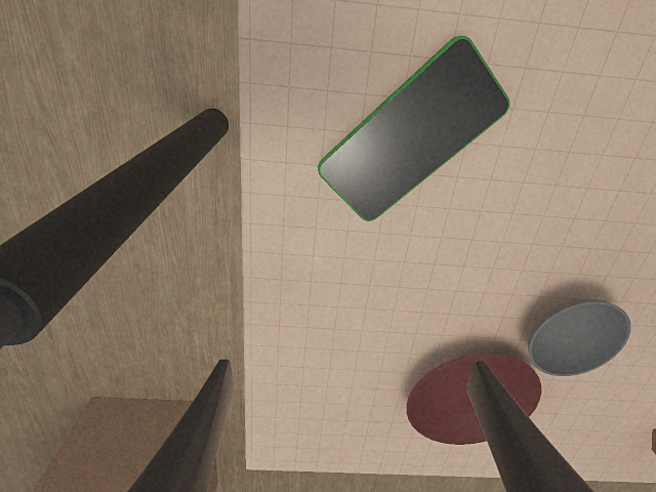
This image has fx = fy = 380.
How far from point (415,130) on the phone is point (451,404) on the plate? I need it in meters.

about 0.344 m

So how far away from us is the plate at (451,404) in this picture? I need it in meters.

about 0.474 m

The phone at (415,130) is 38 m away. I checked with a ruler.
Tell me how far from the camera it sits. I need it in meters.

It looks closer to 0.308 m, so I'd double-check that 38 m.

